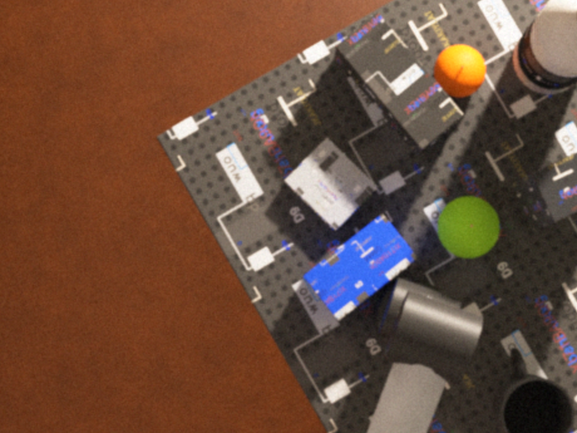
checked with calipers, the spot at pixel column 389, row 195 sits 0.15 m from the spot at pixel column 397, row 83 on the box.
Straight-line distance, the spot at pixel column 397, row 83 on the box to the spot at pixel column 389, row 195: 0.15 m.
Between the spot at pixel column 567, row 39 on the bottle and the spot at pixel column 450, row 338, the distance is 0.39 m.
